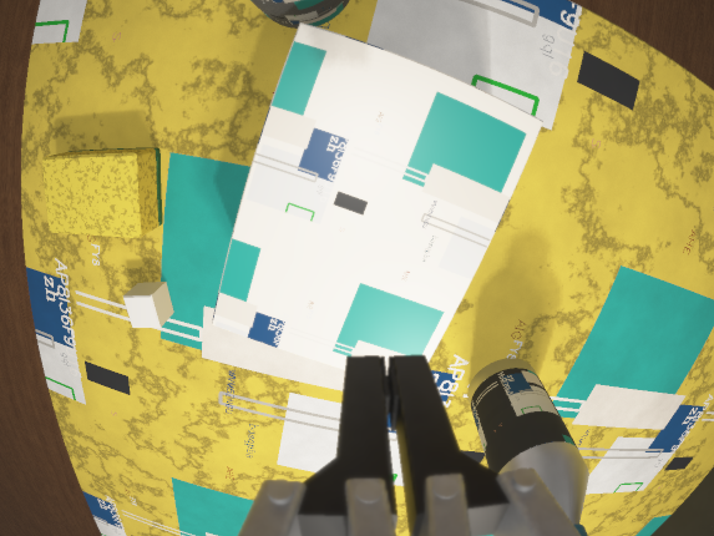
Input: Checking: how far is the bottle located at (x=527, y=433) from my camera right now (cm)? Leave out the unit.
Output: 23.9
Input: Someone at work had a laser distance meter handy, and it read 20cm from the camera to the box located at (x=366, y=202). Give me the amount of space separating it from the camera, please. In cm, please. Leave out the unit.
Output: 20
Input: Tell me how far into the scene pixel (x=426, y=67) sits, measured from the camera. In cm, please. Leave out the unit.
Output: 17.4
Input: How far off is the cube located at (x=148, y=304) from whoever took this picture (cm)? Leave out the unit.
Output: 29.4
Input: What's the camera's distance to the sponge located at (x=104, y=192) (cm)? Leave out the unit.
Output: 25.1
